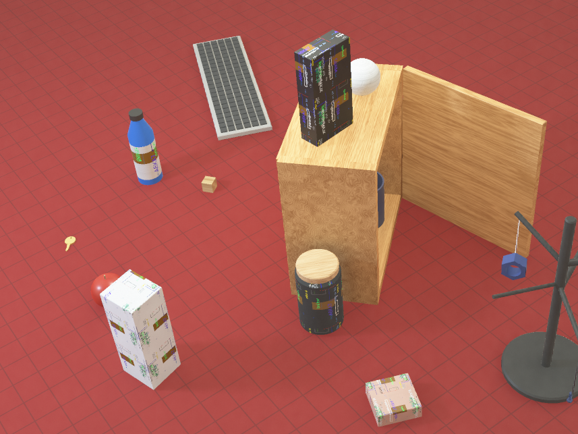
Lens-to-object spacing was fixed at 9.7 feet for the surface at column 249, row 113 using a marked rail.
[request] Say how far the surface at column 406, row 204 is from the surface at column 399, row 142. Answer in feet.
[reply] The Euclidean distance from the surface at column 406, row 204 to the surface at column 399, row 142 measures 0.7 feet.
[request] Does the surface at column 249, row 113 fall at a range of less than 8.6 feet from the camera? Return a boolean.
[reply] false
